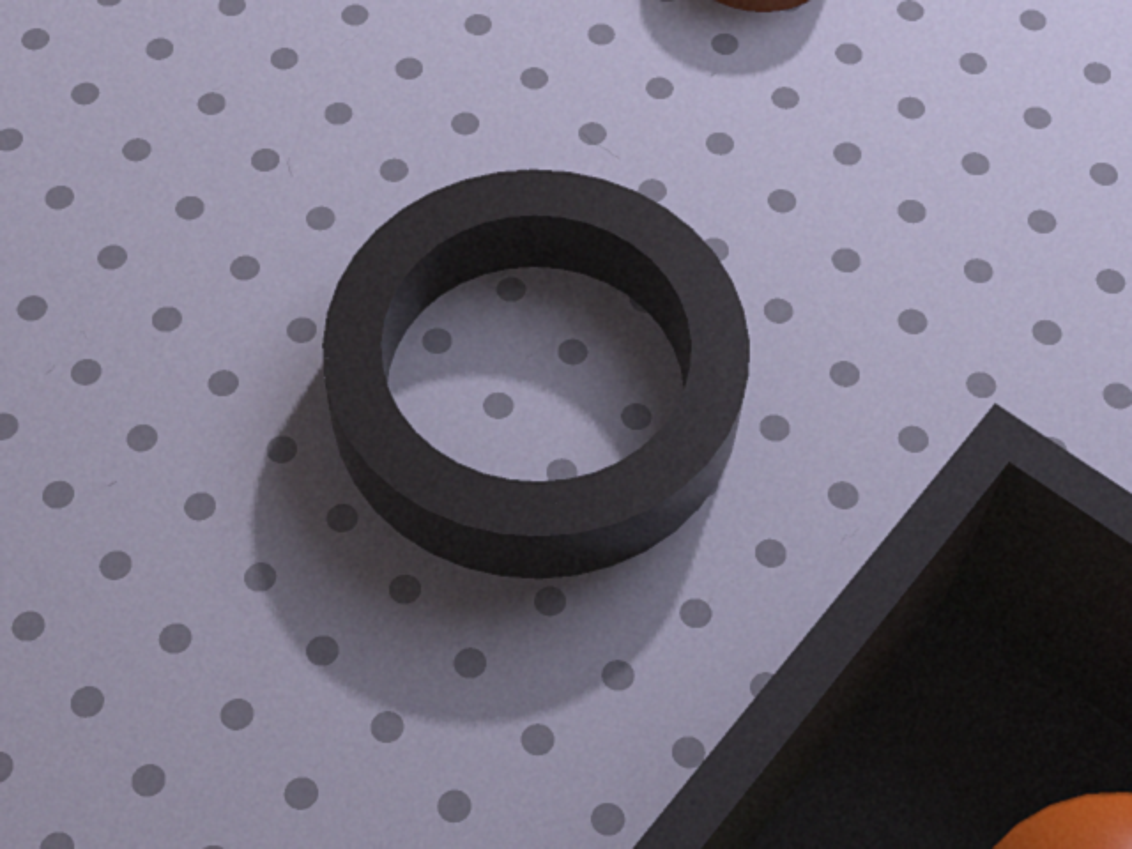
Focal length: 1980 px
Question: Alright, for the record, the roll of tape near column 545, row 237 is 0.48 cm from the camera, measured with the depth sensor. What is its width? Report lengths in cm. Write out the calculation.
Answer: 0.48 cm can't be right, so I'll go by the picture.
Distance from the camera ≈ 48.2 cm
Edges: (324, 374), (749, 374)
Size in pixels = 749 − 324 = 425 px
True size = distance from the camera × size in pixels ÷ focal length = 48.2 × 425 ÷ 1980 = 10.3 cm
